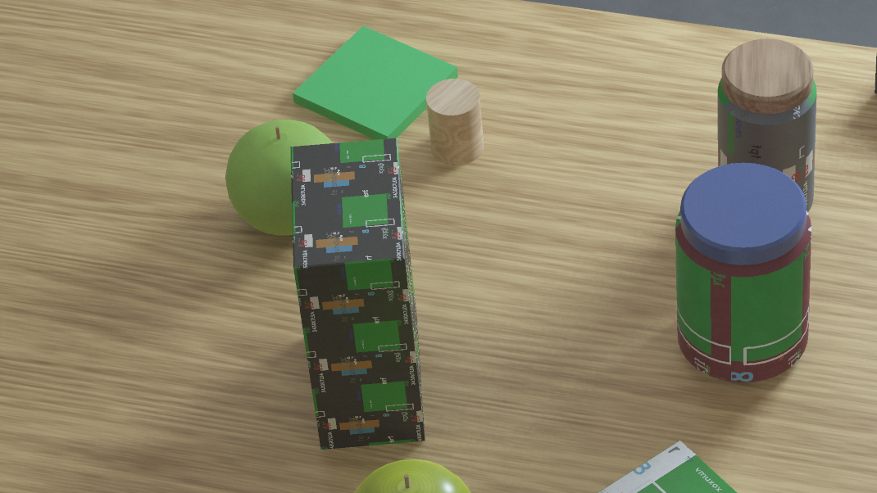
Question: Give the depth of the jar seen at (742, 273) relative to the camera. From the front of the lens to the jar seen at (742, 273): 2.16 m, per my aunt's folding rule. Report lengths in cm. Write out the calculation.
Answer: Distance from the camera ≈ 216.0 cm (your figure)
So the depth is 216.0 cm.
